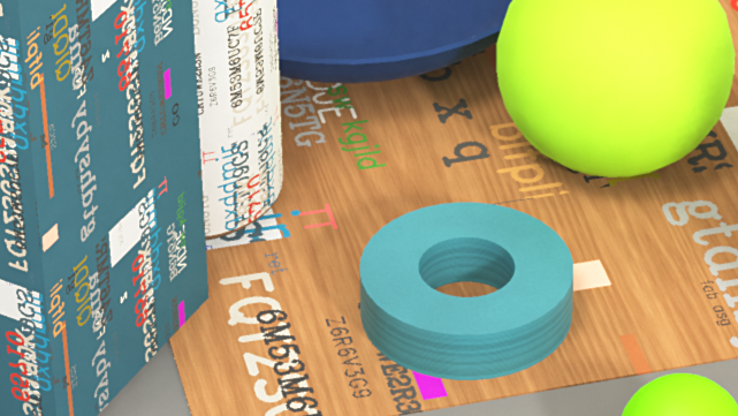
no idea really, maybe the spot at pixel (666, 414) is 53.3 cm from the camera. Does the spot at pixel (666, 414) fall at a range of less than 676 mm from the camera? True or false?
False
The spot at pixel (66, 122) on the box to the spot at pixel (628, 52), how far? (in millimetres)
Around 217 mm, point to point.
